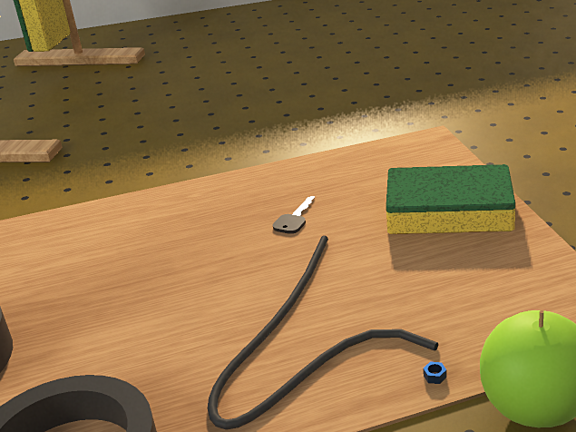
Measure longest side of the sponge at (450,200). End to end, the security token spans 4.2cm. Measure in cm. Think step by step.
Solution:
Distance from the camera ~ 67.1 cm
Opposite edges: (386, 201), (513, 197)
Span in pixels = sqrt((513 - 386)**2 + (201 - 197)**2) = 127 px
Focal length ~ 840 px
Actual span = distance from the camera * span in pixels / focal length = 67.1 * 127 / 840 = 10.1 cm
